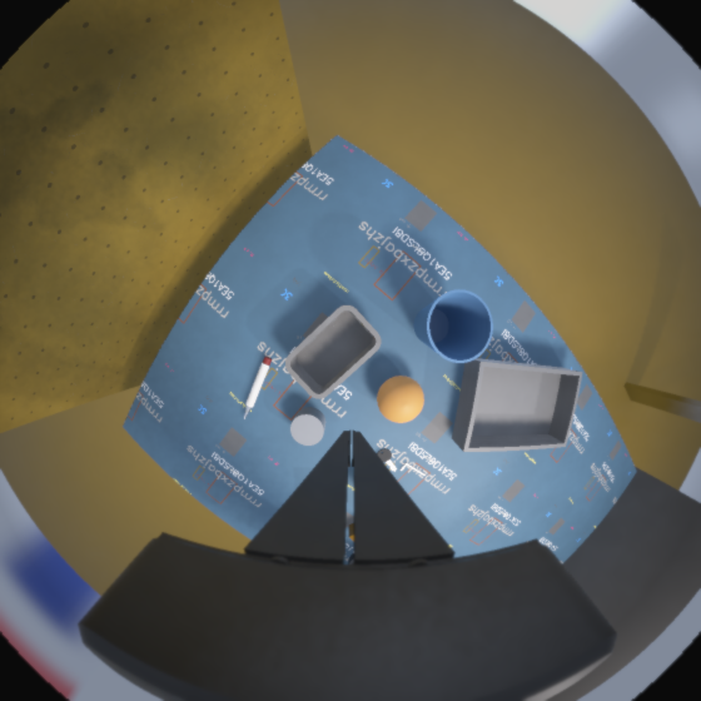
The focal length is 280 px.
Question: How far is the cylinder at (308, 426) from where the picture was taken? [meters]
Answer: Estimated at 0.383 m.

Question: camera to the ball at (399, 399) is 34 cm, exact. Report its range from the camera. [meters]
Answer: Depth: 0.34 m.

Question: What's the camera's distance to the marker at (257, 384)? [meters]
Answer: 0.388 m from the camera.

